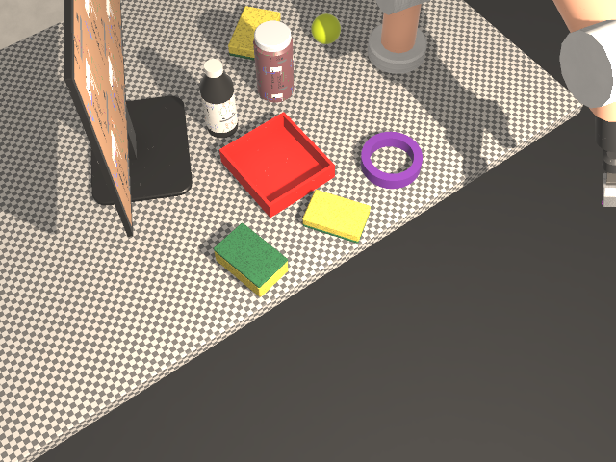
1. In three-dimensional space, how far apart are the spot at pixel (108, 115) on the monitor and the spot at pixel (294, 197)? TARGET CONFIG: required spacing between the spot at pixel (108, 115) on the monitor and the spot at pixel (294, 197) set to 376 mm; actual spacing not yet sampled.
372 mm
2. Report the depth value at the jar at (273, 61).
1316 mm
